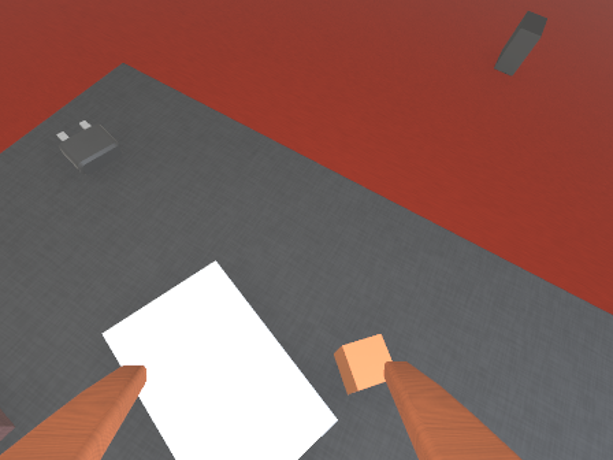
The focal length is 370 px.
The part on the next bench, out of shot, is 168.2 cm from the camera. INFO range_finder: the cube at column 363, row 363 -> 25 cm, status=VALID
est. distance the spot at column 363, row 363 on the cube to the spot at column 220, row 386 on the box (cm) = 9.5
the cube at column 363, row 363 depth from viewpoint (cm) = 25
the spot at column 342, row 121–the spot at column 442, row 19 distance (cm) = 103.2
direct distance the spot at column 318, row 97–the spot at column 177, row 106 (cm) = 134.2
